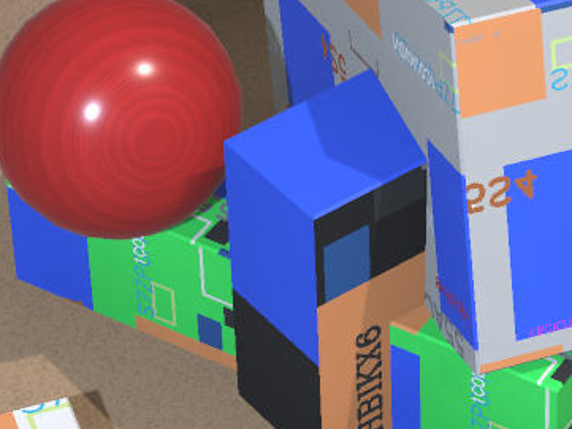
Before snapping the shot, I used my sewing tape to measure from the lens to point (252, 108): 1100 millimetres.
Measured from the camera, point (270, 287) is 961 millimetres away.
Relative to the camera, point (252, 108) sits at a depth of 1100 millimetres.
